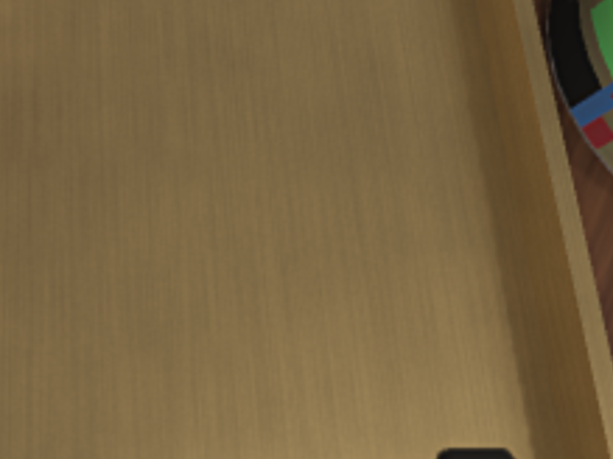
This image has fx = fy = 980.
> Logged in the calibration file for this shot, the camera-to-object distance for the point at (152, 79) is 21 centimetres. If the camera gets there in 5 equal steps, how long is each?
4.2 centimetres.
